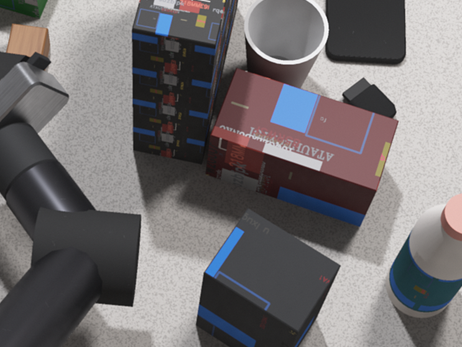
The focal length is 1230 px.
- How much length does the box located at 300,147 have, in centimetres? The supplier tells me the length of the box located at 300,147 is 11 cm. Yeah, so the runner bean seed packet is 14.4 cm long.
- 11 cm
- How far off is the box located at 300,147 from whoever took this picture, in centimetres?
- 78.1 cm
